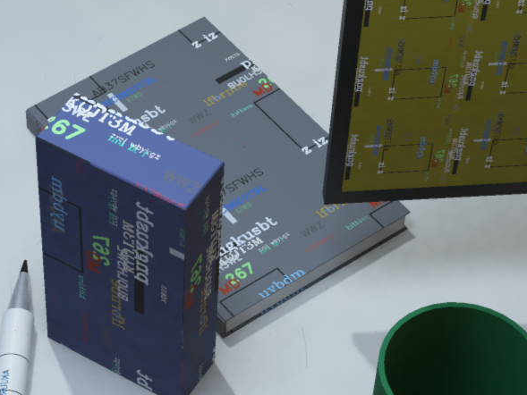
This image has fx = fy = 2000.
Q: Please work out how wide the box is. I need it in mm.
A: 99 mm
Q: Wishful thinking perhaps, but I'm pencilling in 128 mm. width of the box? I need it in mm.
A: 99 mm
